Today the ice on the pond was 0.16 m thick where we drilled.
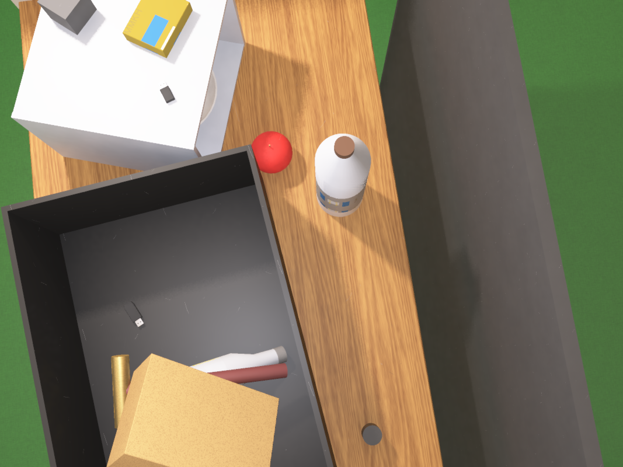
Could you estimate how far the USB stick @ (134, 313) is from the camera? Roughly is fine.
about 1.28 m
